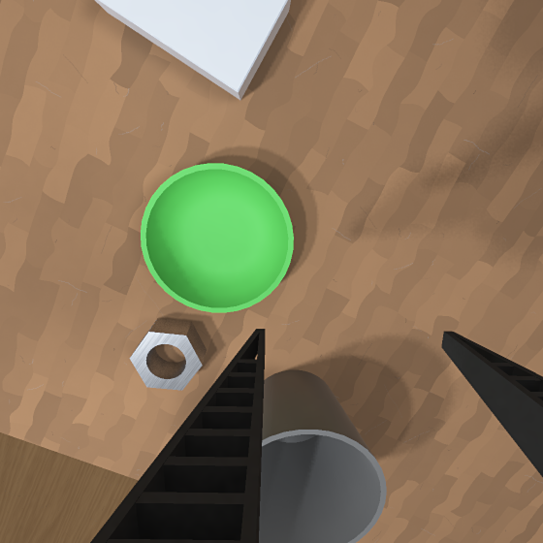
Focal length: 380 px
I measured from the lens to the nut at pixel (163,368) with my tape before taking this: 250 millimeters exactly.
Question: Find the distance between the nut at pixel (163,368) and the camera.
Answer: 250 millimeters.

